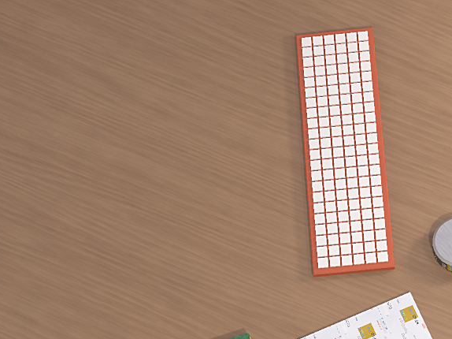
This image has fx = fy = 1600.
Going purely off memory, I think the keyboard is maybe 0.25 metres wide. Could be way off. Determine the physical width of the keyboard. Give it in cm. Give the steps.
Distance from the camera ~ 260.2 cm
Edge pixels: (305, 155), (383, 148)
Apparent size = sqrt((383 - 305)**2 + (155 - 148)**2) = 78 px
True size = distance from the camera * apparent size / focal length = 260.2 * 78 / 1600 = 12.7 cm
